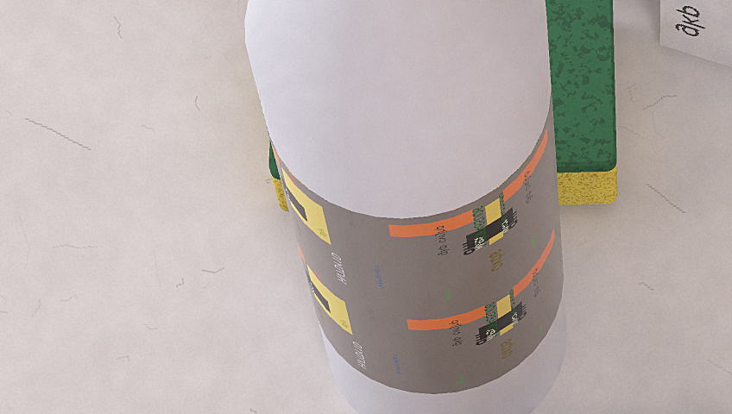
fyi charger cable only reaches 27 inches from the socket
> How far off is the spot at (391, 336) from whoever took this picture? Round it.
I'd estimate 28 inches.
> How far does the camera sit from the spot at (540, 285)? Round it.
28 inches.
